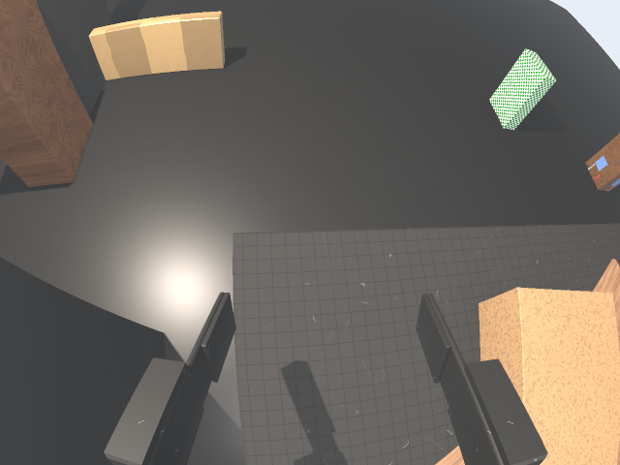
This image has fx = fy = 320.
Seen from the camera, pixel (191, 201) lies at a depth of 1017 millimeters.
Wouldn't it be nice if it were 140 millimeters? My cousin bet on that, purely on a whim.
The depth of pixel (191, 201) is 1017 millimeters.
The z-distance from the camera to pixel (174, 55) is 1183 millimeters.
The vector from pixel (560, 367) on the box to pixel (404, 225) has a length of 942 millimeters.
